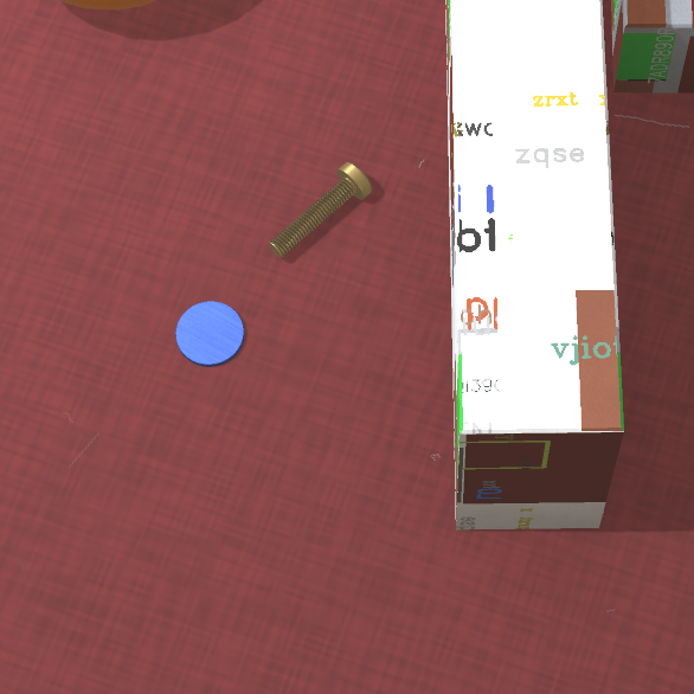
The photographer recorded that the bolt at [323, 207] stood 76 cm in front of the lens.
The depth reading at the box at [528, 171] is 65.9 cm.
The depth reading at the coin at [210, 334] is 75.2 cm.
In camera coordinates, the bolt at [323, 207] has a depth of 76 cm.
